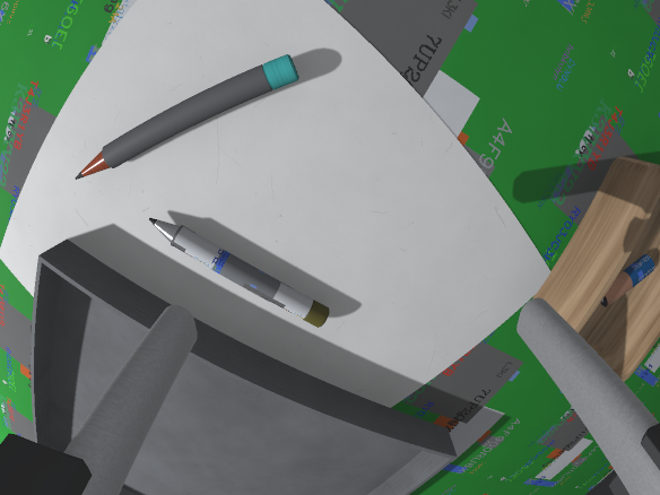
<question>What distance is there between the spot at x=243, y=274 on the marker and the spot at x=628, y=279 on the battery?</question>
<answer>246 mm</answer>
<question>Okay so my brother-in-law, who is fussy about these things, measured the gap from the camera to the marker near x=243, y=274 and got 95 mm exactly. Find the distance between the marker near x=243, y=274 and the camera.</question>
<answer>95 mm</answer>
